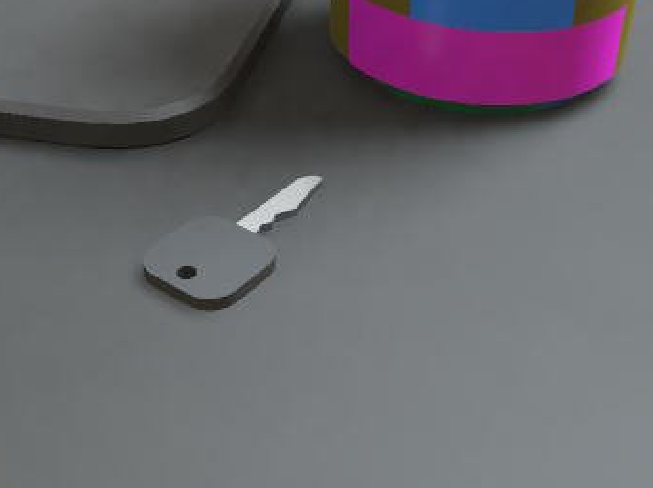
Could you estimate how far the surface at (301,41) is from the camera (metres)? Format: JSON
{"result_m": 0.27}
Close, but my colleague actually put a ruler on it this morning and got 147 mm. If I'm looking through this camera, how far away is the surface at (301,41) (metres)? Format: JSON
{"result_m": 0.147}
